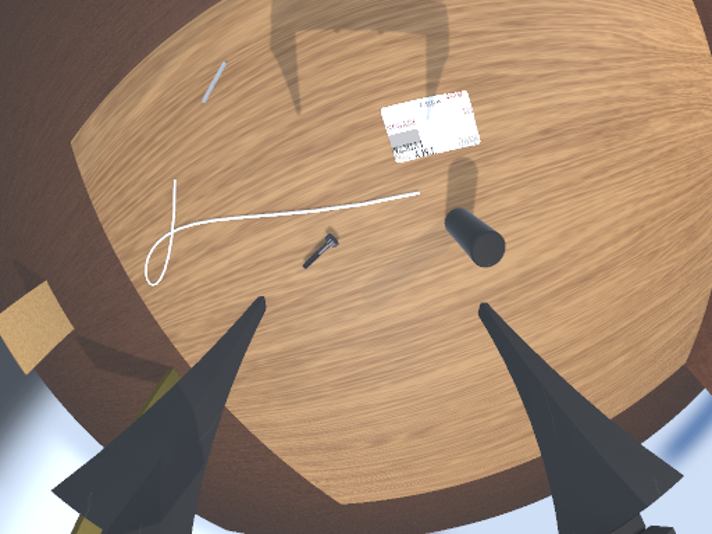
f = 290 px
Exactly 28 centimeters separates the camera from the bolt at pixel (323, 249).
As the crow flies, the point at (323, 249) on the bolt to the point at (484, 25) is 28.5 centimeters.
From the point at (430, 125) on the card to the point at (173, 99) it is 26.9 centimeters.
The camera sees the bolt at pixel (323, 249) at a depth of 28 centimeters.
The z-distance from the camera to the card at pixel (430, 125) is 23.6 centimeters.
